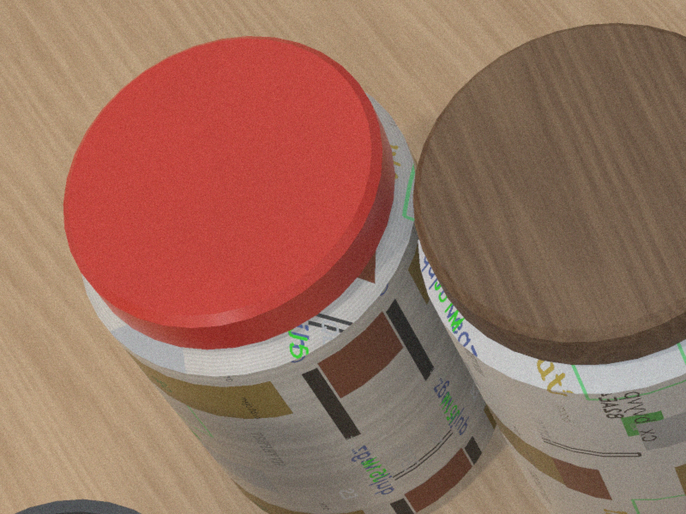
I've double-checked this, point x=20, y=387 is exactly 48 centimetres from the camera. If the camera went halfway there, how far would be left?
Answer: 24 centimetres
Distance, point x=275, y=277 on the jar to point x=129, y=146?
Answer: about 4 centimetres
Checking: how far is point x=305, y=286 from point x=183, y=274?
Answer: about 2.1 centimetres
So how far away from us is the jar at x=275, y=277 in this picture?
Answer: about 36.6 centimetres
